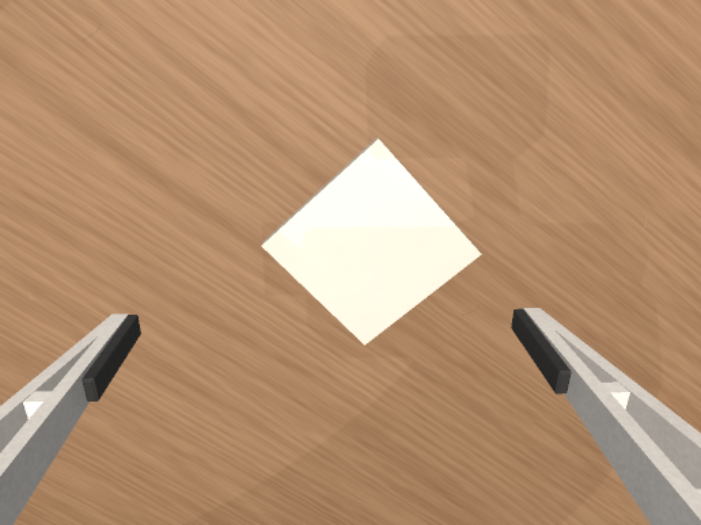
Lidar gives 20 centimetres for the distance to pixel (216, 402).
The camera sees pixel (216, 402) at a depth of 20 centimetres.
